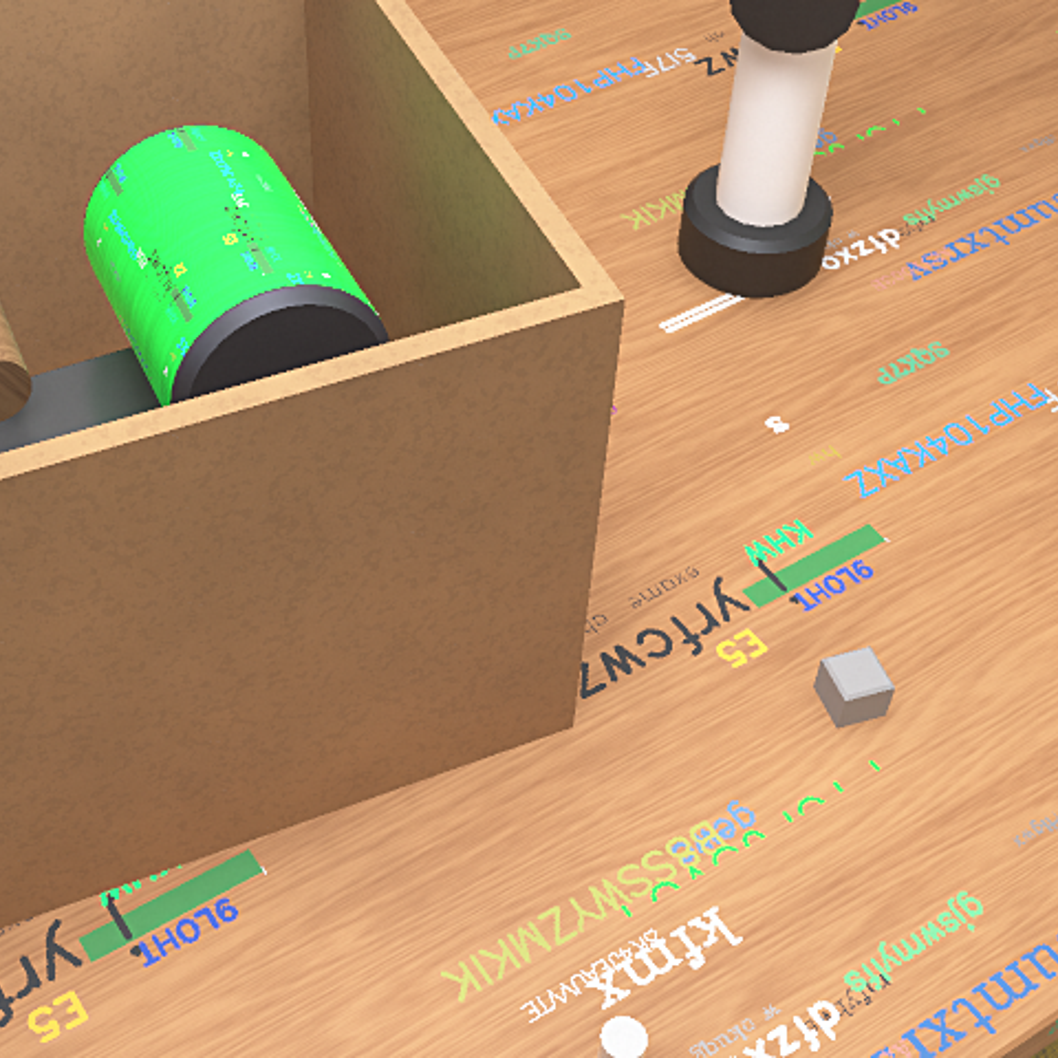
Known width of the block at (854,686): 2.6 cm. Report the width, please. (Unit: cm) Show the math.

Real size = 2.6 cm, as given
Answer: 2.6 cm
